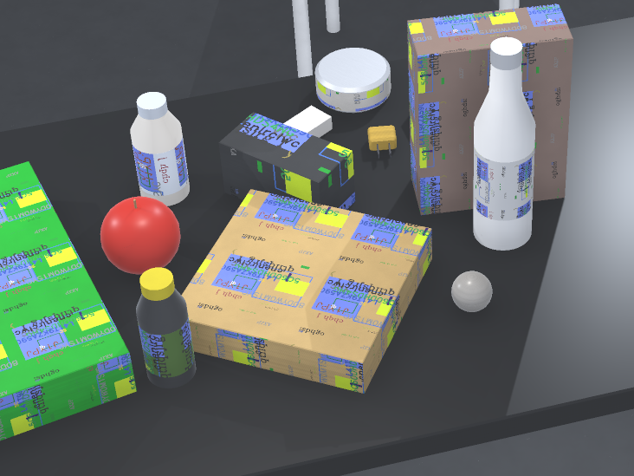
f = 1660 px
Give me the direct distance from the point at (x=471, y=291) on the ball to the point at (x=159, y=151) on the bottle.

0.36 m

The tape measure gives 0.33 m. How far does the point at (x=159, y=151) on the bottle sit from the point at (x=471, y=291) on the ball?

0.33 m

